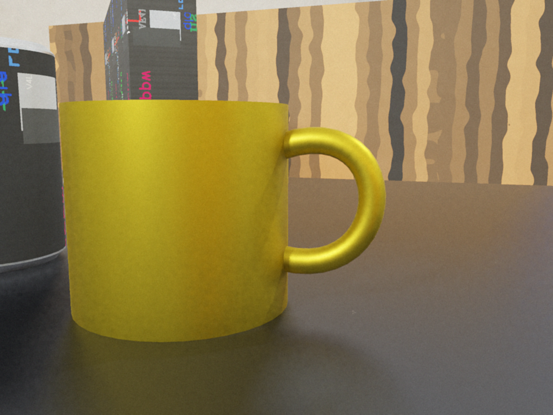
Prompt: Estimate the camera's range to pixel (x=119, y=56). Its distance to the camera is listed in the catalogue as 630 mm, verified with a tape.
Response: 630 mm.

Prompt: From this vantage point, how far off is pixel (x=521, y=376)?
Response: 195 mm.

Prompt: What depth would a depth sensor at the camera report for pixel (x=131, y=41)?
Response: 526 mm.

